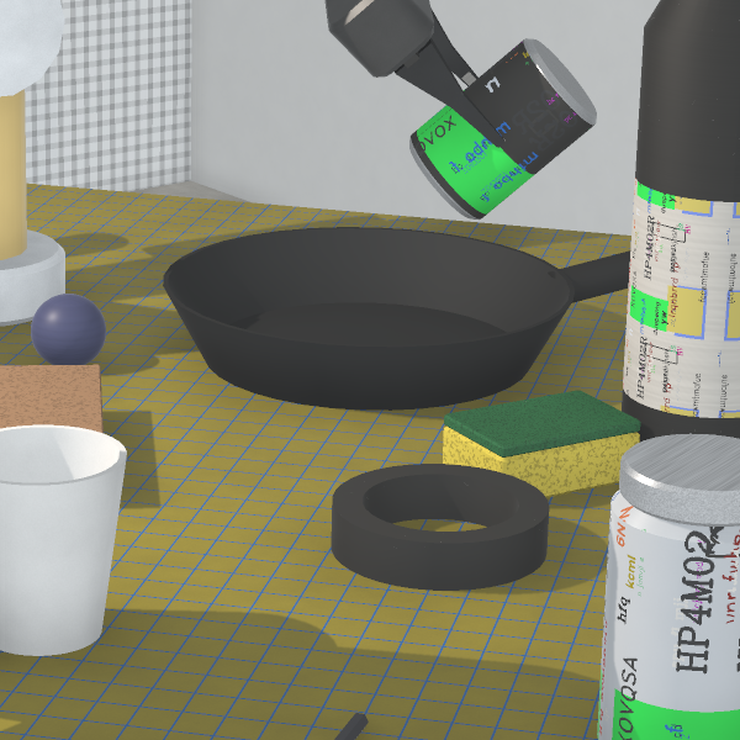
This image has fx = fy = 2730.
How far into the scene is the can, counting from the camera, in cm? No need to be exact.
179 cm
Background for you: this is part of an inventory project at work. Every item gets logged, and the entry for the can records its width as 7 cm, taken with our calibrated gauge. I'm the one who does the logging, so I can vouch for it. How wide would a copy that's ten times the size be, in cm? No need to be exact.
70 cm
